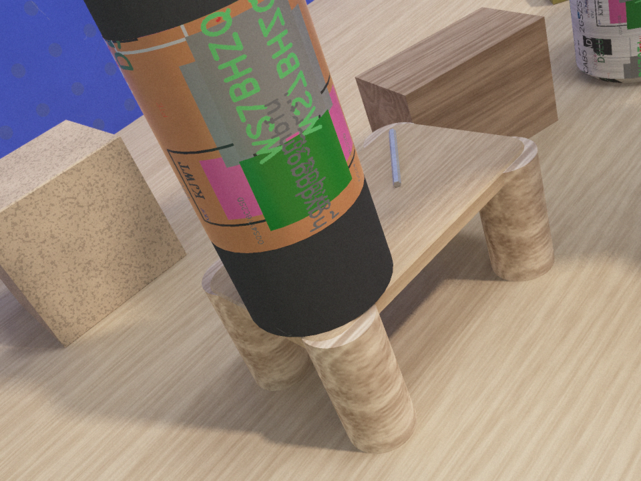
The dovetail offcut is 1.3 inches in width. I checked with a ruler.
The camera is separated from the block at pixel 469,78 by 14.5 inches.
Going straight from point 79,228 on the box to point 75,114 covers 11.6 inches.
